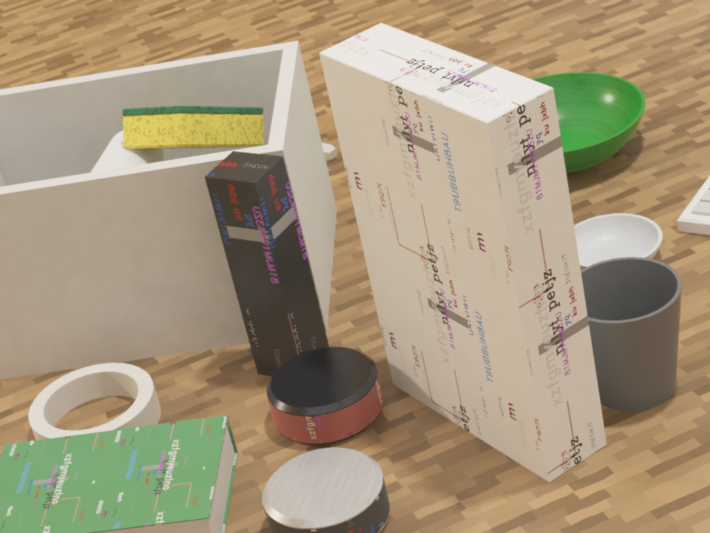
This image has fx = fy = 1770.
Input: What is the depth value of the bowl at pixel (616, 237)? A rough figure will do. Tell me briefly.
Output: Approximately 1.5 metres.
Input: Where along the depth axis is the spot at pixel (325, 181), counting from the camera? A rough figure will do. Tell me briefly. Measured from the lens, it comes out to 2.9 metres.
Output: It's 2.9 metres away.
